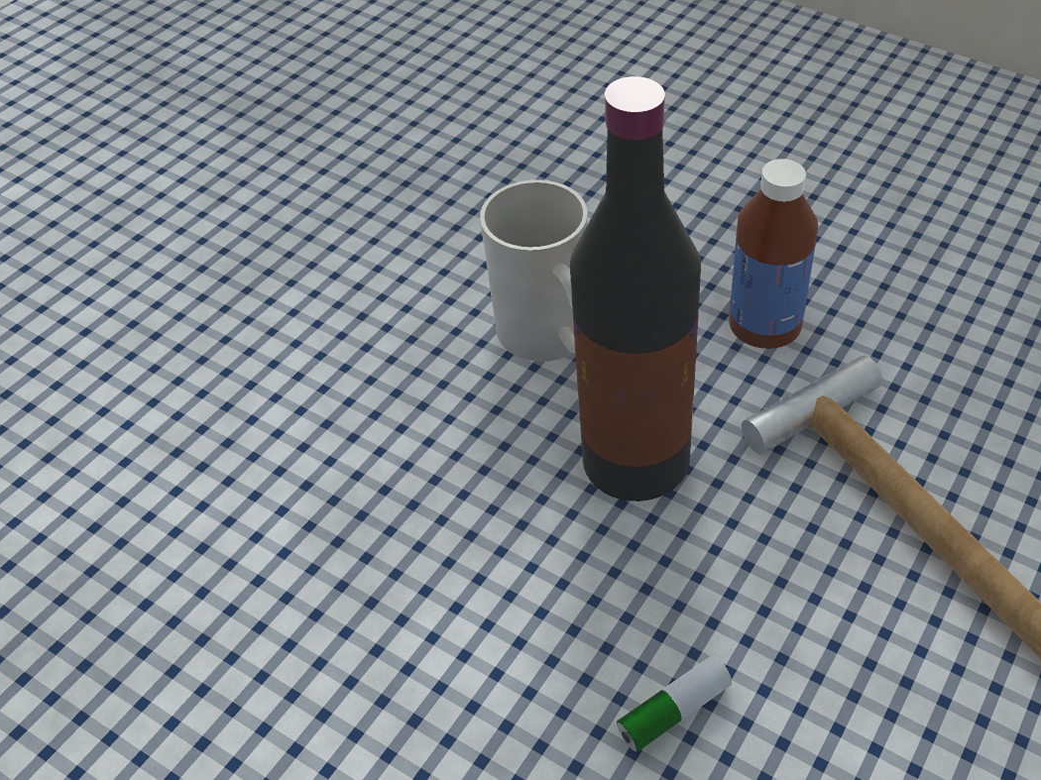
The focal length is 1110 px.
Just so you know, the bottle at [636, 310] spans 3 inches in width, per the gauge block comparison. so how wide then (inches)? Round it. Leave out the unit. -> 3
